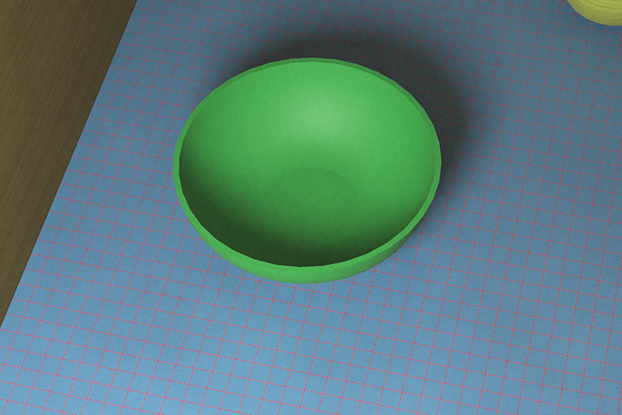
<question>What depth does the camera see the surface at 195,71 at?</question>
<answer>approximately 0.868 metres</answer>
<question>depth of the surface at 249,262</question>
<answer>approximately 0.735 metres</answer>
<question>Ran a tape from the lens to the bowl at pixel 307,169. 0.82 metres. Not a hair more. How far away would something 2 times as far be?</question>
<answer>1.64 metres</answer>
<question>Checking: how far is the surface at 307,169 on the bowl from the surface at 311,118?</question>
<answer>approximately 0.028 metres</answer>
